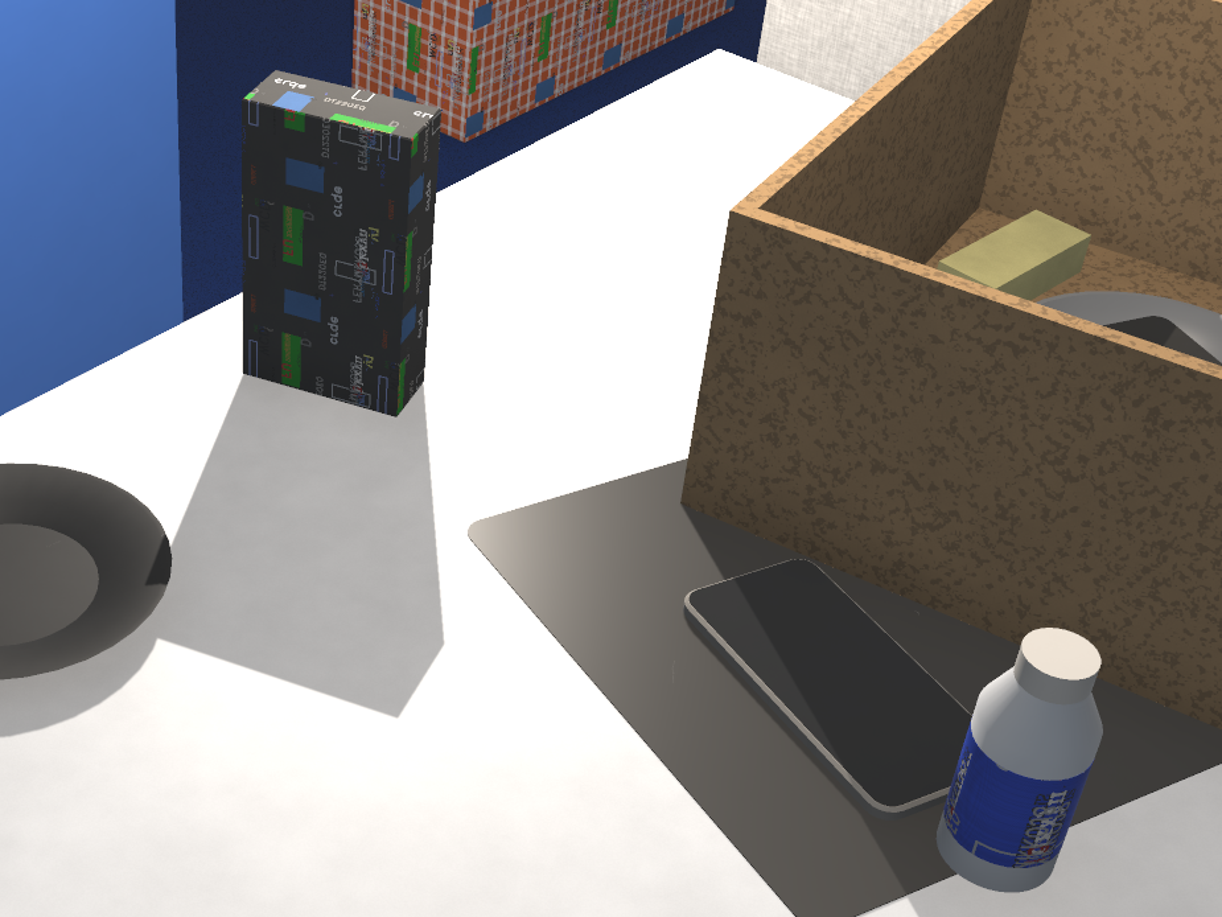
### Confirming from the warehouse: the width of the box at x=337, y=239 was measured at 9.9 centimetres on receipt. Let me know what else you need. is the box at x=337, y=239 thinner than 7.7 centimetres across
No.

